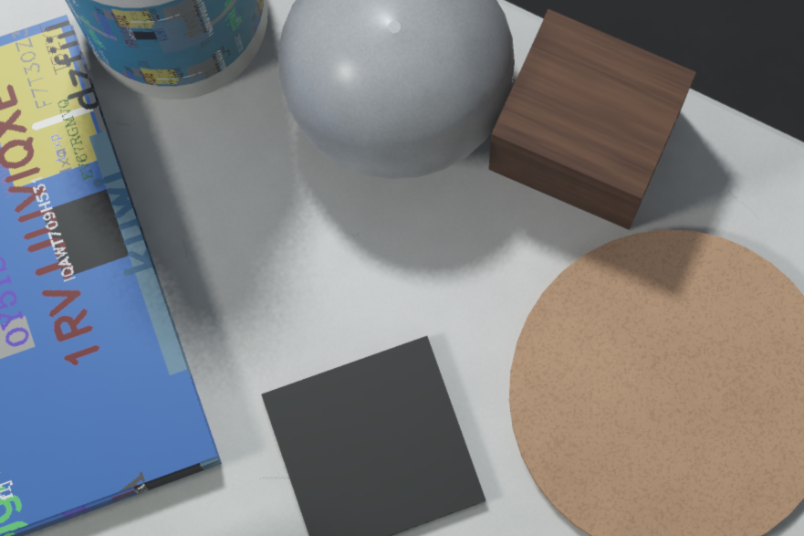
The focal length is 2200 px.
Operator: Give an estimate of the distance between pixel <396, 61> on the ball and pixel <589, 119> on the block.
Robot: My estimate is 5.9 centimeters.
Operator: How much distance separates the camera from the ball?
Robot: Around 59.2 centimeters.
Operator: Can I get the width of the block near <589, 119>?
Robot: Looks like 4.6 centimeters.
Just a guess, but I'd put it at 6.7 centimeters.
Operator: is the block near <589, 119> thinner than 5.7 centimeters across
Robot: yes
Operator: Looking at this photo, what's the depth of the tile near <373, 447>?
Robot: The camera is 62.9 centimeters from the tile near <373, 447>.
